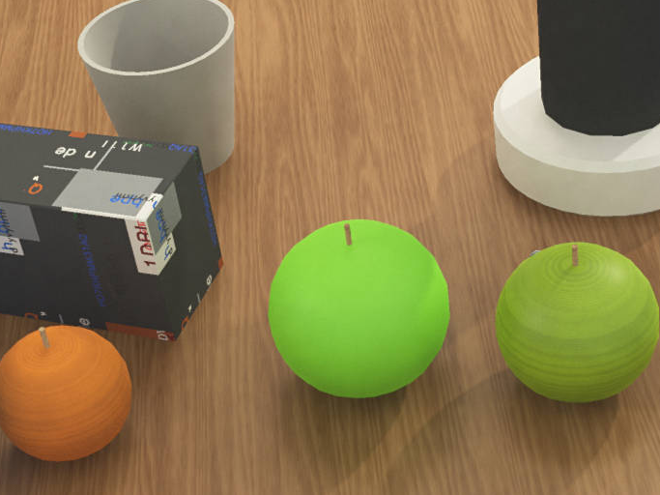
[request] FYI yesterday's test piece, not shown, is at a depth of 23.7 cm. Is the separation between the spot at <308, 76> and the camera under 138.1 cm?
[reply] Yes
